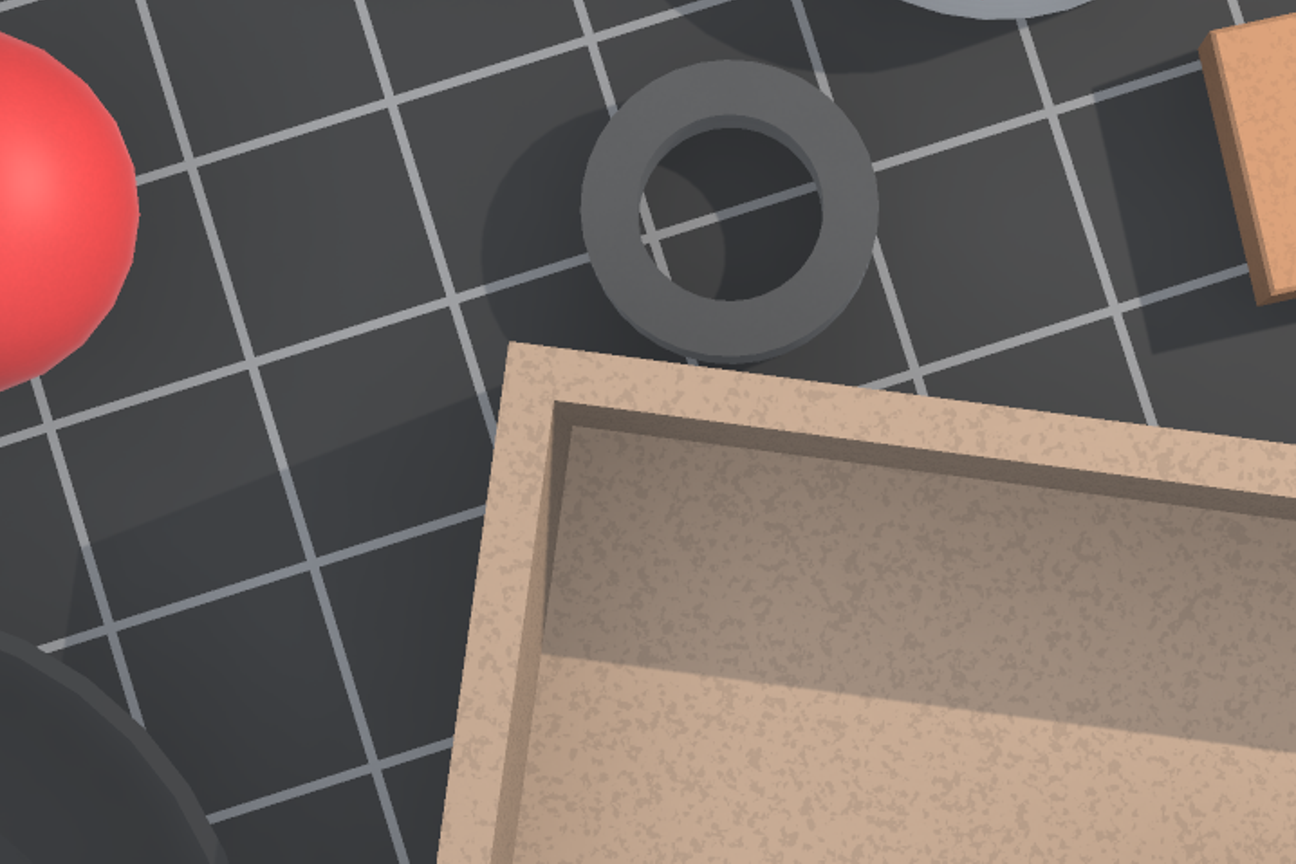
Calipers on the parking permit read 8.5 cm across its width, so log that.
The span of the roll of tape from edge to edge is 5.1 cm.
